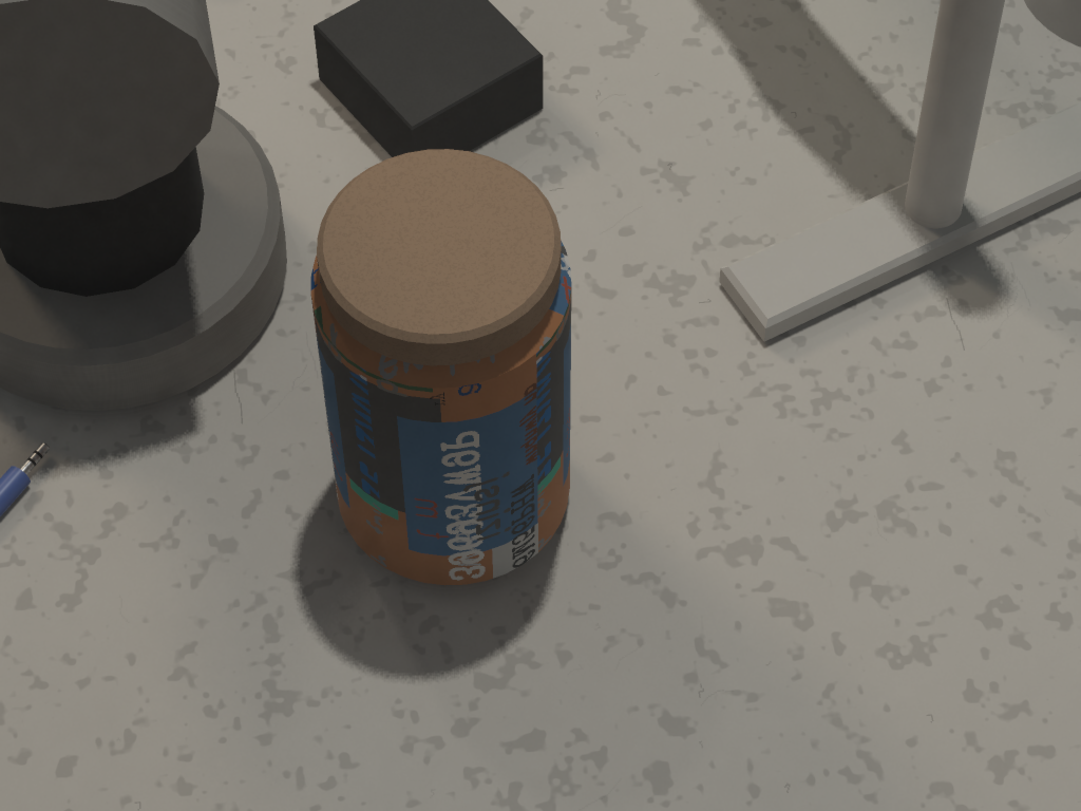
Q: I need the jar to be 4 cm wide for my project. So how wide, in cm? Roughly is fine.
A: 8
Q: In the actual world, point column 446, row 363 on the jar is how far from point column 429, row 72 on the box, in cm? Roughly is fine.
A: 22
